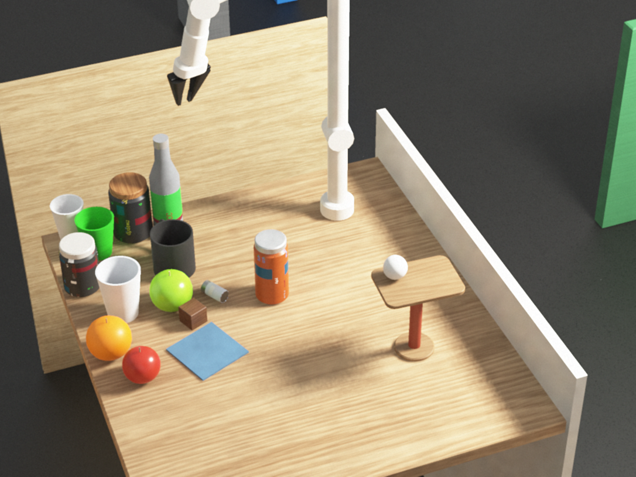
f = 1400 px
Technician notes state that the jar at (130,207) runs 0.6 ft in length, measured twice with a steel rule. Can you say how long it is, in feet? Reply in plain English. The span of the jar at (130,207) along its longest direction is 0.6 ft.
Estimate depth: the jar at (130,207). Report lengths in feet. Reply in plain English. The distance from the camera to the jar at (130,207) is 11.6 ft.
